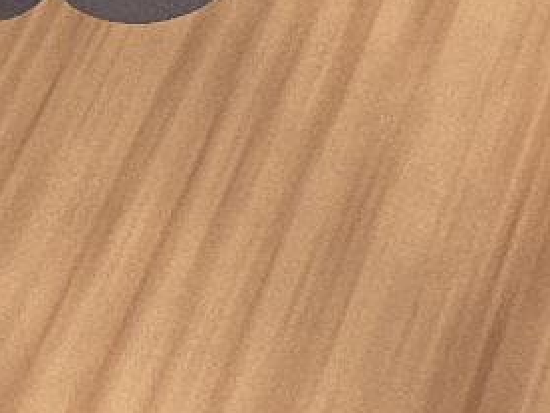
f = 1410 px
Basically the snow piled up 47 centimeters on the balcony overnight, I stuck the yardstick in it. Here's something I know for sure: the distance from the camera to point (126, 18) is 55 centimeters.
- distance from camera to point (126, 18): 55 centimeters
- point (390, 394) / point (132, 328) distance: 9 centimeters
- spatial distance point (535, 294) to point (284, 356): 9 centimeters
